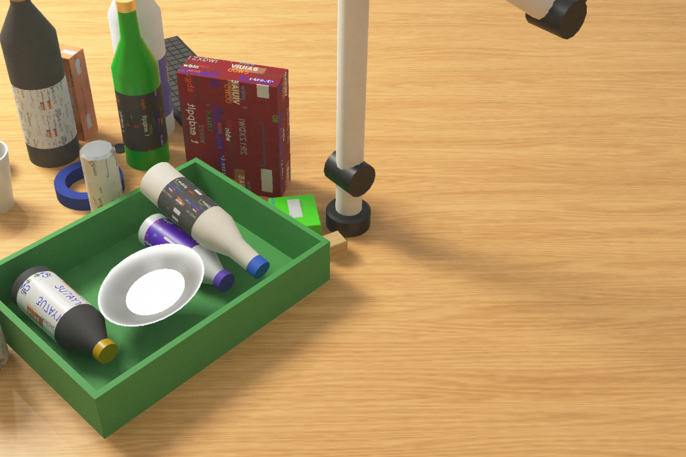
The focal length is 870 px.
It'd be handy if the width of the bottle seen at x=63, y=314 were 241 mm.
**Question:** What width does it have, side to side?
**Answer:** approximately 64 mm

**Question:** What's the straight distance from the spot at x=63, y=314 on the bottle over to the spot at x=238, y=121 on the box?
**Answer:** approximately 414 mm

